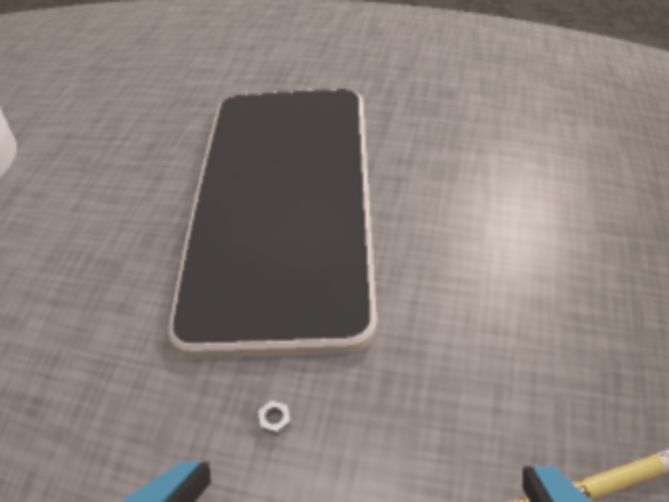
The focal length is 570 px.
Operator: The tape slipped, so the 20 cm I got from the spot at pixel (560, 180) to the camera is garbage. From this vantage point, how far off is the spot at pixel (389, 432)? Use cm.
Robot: 17.8 cm
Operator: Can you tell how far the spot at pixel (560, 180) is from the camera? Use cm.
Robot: 25.4 cm
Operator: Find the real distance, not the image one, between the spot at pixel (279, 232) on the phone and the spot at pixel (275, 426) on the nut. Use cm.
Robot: 8.2 cm
